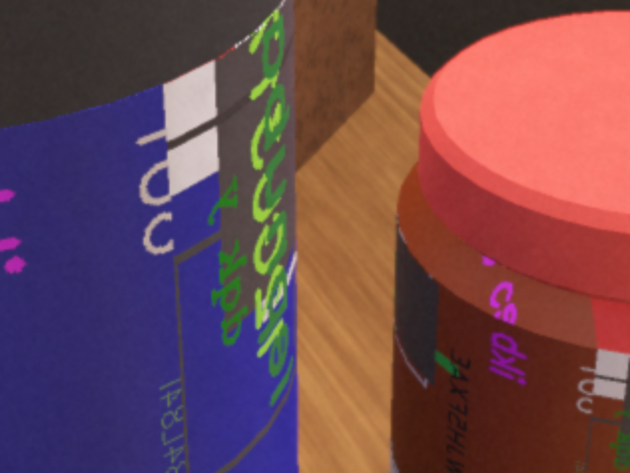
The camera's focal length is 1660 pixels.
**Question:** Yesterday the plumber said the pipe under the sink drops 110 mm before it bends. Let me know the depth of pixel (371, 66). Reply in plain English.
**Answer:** I'd say 518 mm.

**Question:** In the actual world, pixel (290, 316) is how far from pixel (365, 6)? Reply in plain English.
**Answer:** The distance is about 302 mm.

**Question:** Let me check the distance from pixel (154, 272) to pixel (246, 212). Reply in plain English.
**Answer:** About 15 mm apart.

